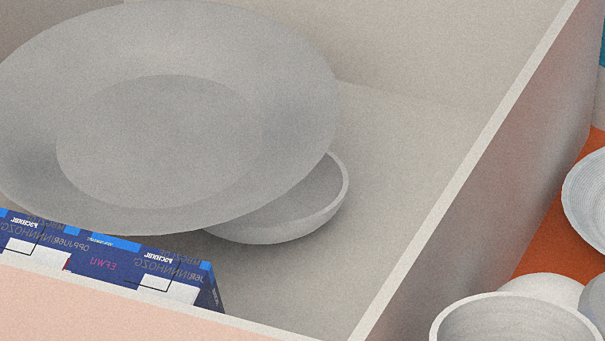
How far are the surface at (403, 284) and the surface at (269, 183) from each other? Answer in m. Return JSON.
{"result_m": 0.155}
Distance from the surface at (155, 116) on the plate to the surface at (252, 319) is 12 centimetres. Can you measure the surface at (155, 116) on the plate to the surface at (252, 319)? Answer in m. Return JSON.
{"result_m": 0.12}
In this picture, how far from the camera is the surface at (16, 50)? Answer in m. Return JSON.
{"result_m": 1.065}
